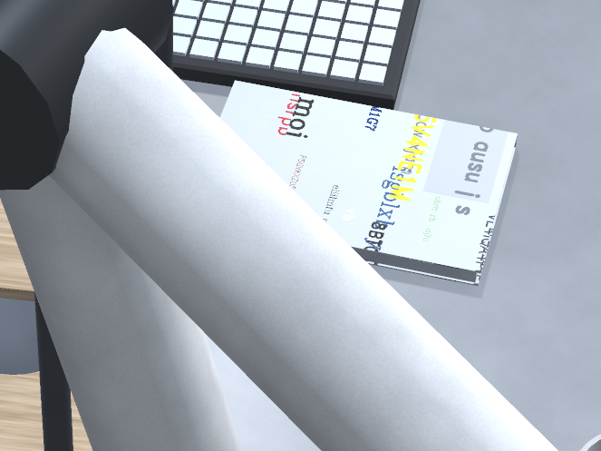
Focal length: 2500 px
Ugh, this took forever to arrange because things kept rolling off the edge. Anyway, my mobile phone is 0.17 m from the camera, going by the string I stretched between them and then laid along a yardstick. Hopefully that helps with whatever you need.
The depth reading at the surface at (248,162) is 0.88 m.
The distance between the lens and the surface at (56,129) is 0.87 m.
